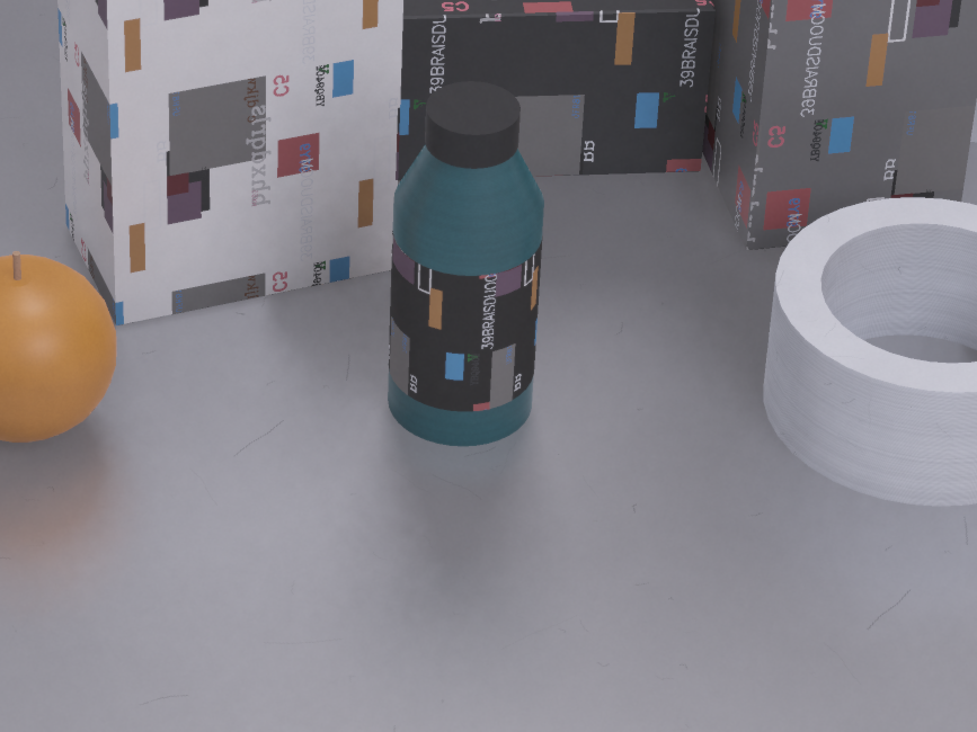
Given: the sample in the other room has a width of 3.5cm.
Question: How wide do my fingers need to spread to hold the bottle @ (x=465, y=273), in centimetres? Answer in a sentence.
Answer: The width across the bottle @ (x=465, y=273) works out to 4.8cm.

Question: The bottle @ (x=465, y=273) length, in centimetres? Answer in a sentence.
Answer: Along its longest axis, the bottle @ (x=465, y=273) measures 12.5cm.

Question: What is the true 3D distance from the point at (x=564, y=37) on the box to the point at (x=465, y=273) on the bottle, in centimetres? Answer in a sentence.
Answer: Between the point at (x=564, y=37) on the box and the point at (x=465, y=273) on the bottle, the distance is 15.9cm.

